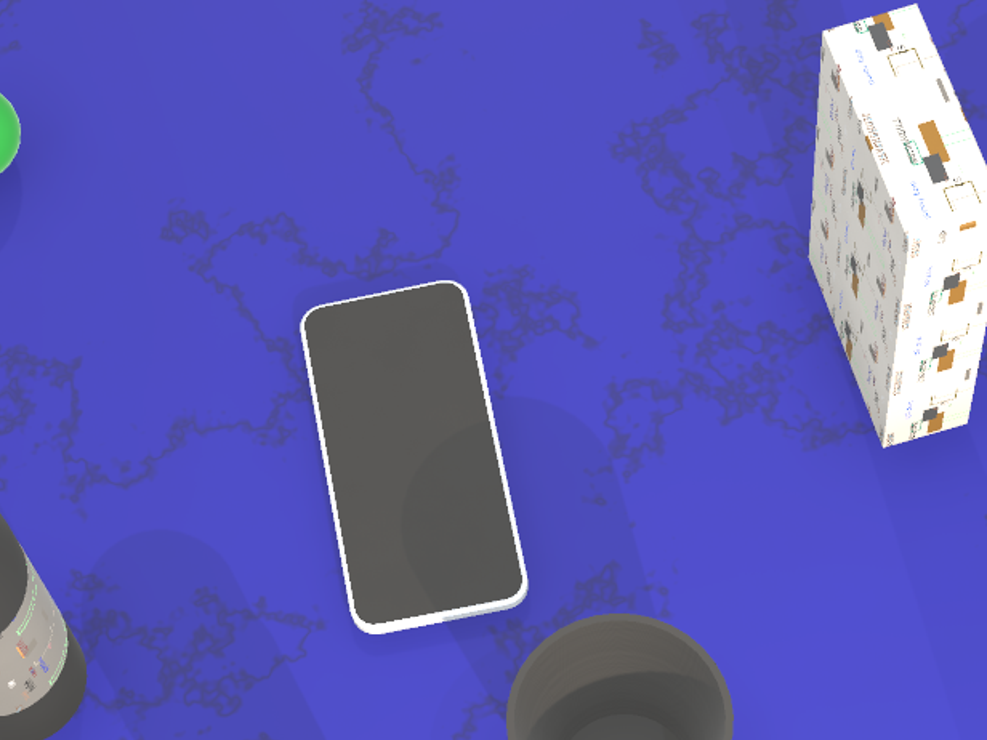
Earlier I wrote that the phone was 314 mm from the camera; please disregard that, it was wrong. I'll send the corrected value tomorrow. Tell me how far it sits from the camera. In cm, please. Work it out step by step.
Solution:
True size ≈ 7.4 cm
Opposite edges: (328, 474), (497, 440)
Size in pixels = √((497 - 328)² + (474 - 440)²) = 172 px
Focal length ≈ 2820 px
Depth = focal length × true size / size in pixels = 2820 × 7.4 / 172 = 121.3 cm
